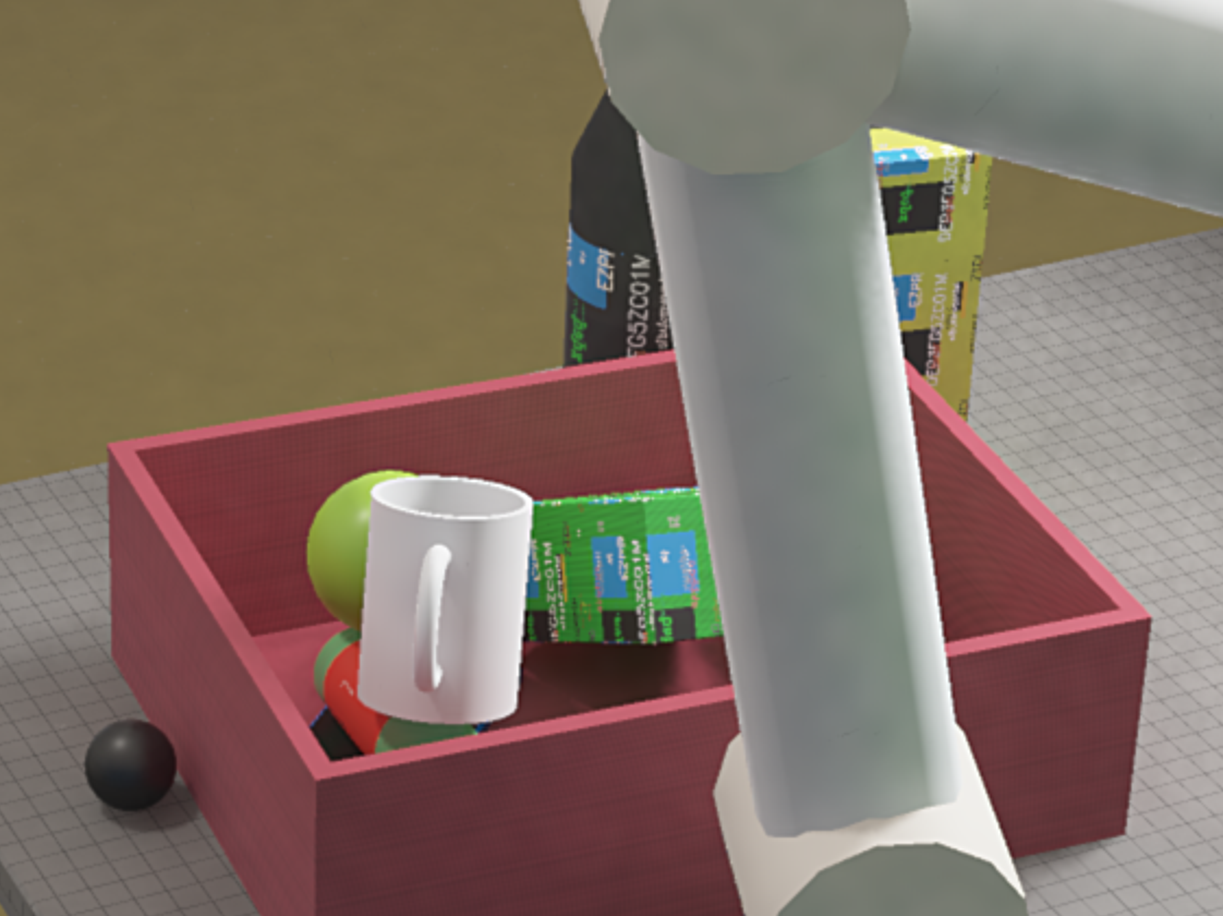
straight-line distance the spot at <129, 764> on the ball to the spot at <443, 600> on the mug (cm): 18
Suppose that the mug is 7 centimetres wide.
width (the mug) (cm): 7
